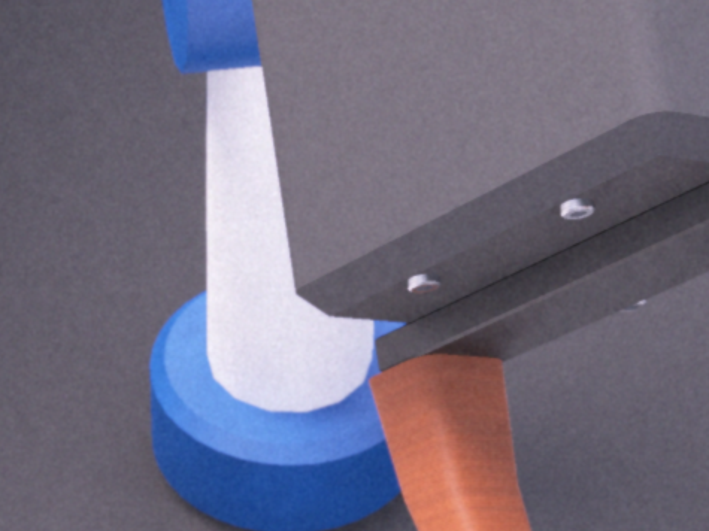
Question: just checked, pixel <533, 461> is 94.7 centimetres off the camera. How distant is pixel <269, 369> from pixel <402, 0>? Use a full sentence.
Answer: Pixel <402, 0> and pixel <269, 369> are 40.1 centimetres apart.

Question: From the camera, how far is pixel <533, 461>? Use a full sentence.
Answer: The depth of pixel <533, 461> is 94.7 centimetres.

